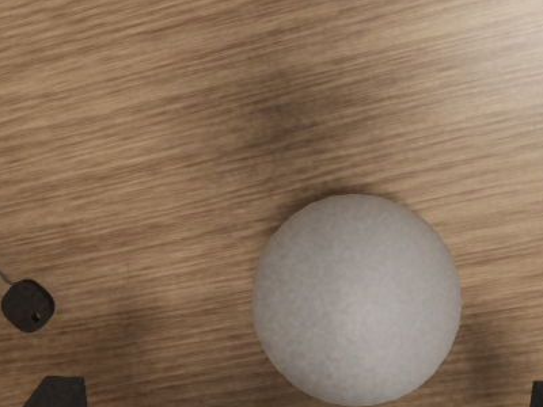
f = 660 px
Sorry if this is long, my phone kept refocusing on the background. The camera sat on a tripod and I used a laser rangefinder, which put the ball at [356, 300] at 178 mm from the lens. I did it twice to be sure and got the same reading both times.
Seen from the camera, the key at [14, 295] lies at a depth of 274 mm.
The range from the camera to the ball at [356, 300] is 178 mm.
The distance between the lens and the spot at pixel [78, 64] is 253 mm.
